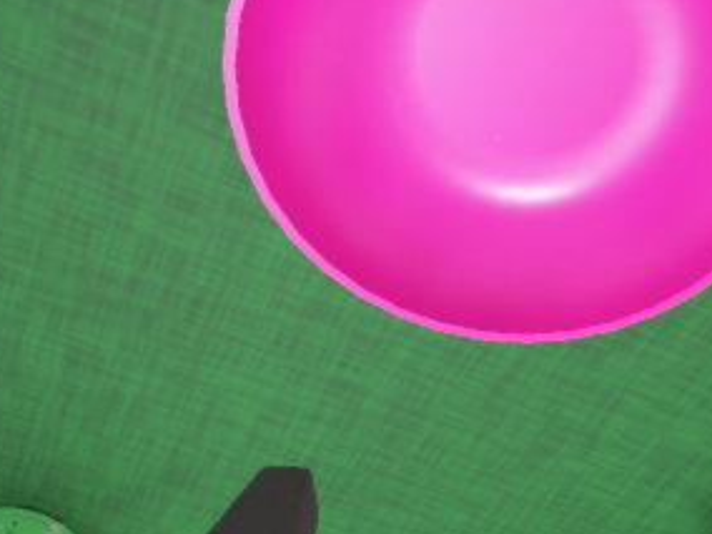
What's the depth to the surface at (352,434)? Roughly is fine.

40cm.

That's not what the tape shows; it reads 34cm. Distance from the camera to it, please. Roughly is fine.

34cm.

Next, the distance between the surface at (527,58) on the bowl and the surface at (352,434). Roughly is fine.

15cm.

